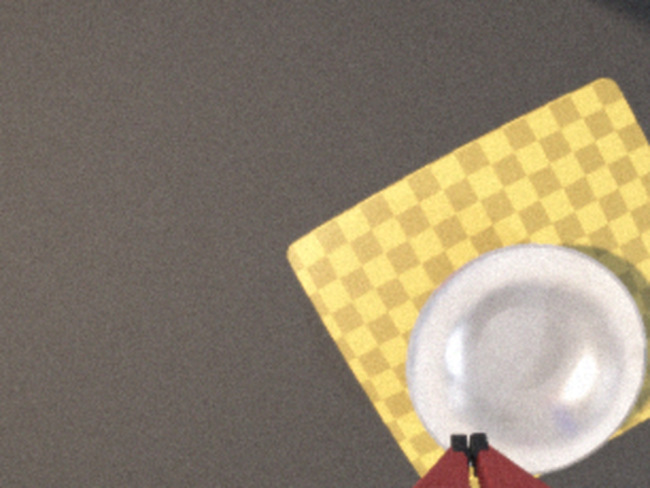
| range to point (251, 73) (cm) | 37.8 |
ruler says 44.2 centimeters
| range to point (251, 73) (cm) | 44.2 |
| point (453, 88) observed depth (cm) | 39.3 |
